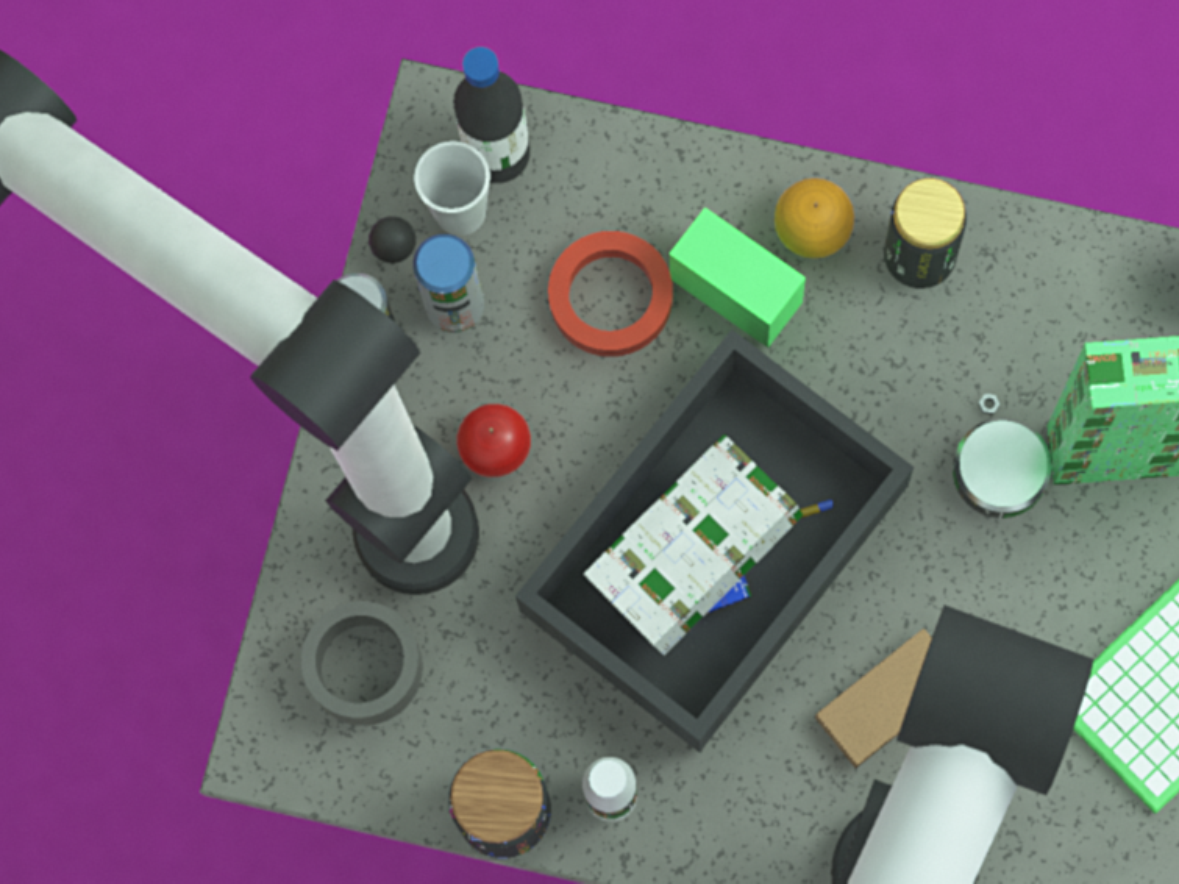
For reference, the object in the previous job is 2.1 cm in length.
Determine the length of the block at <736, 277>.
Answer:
It's 12 cm long.
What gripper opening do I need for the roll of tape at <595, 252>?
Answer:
11 cm wide.
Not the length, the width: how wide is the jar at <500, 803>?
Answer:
That'd be about 8 cm.
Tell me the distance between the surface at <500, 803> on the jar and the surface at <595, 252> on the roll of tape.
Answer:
51 cm or so.
